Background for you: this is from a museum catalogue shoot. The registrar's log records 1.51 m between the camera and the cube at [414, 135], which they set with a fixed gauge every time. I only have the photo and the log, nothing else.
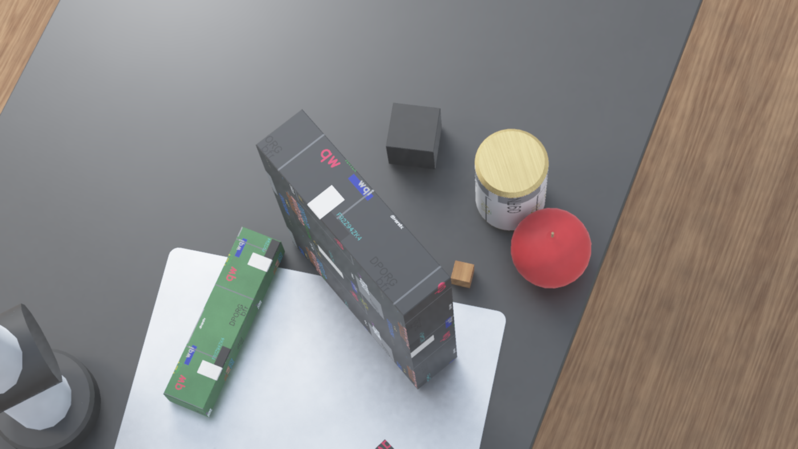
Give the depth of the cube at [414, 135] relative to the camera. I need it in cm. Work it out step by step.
Depth ≈ 151.0 cm (given)
So the depth is 151.0 cm.
